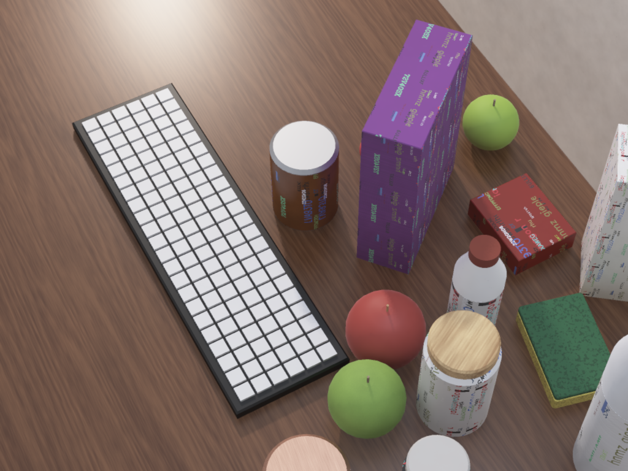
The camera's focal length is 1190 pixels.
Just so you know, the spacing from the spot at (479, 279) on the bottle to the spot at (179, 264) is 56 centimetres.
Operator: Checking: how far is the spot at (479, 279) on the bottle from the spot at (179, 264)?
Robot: 56 centimetres
